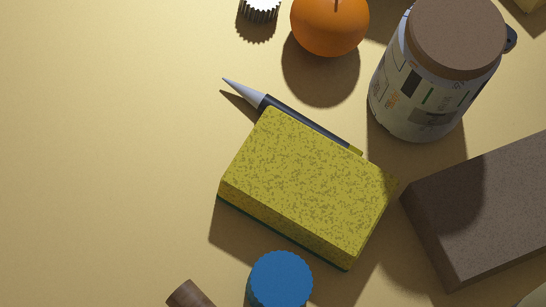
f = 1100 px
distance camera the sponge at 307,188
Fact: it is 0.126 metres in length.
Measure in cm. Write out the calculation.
Real span ≈ 12.6 cm (as stated)
Edge pixels: (239, 149), (374, 227)
Span in pixels = √((374 - 239)² + (227 - 149)²) = 156 px
Depth = focal length · real span / span in pixels = 1100 · 12.6 / 156 = 88.8 cm
